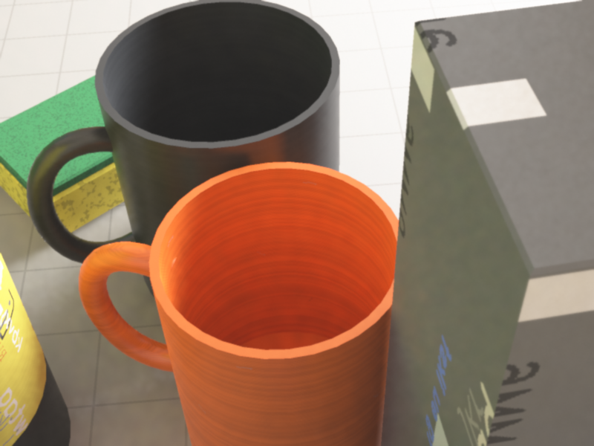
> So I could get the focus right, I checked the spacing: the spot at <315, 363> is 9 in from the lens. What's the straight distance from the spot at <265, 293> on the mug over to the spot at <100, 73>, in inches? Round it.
4
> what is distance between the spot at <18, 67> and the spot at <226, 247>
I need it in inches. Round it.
9
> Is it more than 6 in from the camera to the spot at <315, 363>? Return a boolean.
true
